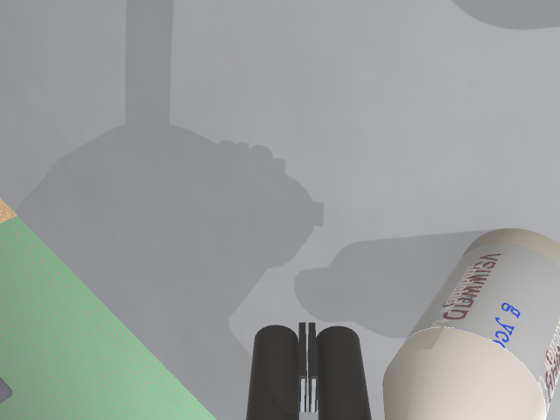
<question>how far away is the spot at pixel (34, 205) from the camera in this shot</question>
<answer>505 mm</answer>
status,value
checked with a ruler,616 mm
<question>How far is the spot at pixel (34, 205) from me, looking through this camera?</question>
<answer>616 mm</answer>
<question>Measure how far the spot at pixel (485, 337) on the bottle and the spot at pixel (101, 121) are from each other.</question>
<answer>373 mm</answer>
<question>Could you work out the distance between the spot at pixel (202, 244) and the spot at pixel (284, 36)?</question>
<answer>206 mm</answer>
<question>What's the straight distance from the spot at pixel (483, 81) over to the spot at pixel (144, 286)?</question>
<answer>397 mm</answer>
